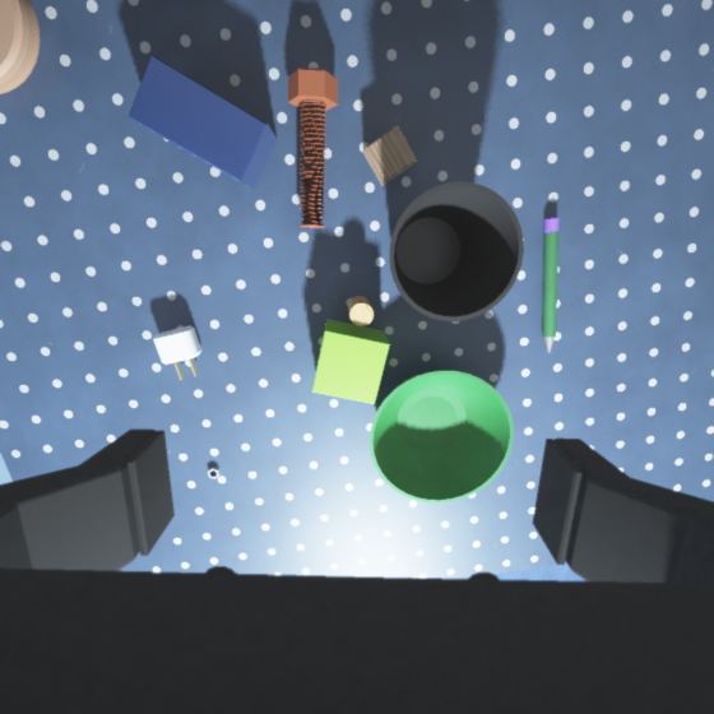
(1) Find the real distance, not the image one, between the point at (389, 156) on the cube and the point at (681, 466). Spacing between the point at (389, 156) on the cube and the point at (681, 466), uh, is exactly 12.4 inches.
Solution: 12.4 inches
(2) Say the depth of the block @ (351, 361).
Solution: 9.8 inches
